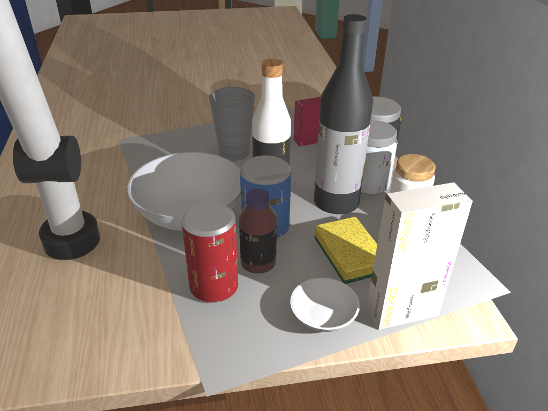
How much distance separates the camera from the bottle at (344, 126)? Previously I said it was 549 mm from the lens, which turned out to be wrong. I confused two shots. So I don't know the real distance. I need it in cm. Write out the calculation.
Real span ≈ 7.3 cm
Edges: (320, 110), (370, 117)
Span in the image = √((370 - 320)² + (117 - 110)²) = 50 px
Focal length ≈ 530 px
Depth = focal length · real span / span in the image = 530 · 7.3 / 50 = 77.4 cm
